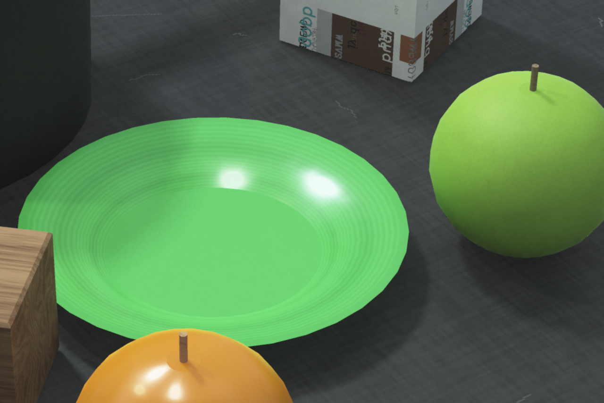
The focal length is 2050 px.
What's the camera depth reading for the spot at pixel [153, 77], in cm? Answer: 86.6 cm
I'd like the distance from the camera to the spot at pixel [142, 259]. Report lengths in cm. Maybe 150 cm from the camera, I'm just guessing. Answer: 75.6 cm
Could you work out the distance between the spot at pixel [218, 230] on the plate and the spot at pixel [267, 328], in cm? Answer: 7.3 cm
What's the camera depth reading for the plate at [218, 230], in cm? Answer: 77.2 cm
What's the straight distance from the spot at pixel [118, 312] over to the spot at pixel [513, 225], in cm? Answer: 14.4 cm
